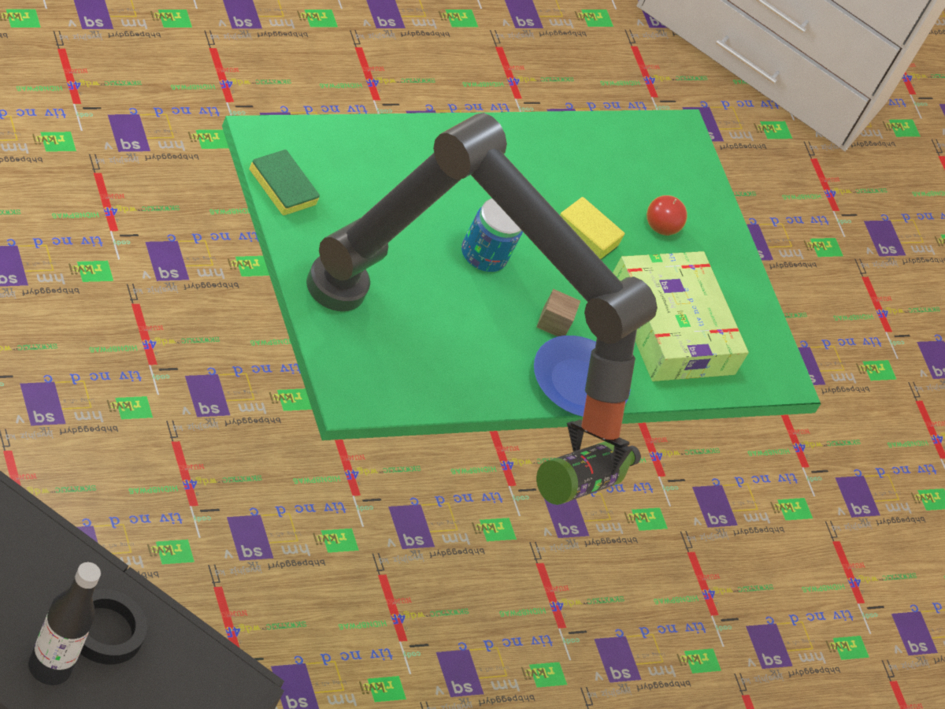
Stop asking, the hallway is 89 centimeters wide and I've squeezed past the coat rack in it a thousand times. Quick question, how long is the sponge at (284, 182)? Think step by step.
Distance from the camera ≈ 556.4 cm
Edge pixels: (265, 155), (303, 208)
Apparent size = √((303 - 265)² + (208 - 155)²) = 65 px
Focal length ≈ 3460 px
Actual size = distance from the camera · apparent size / focal length = 556.4 · 65 / 3460 = 10.5 cm
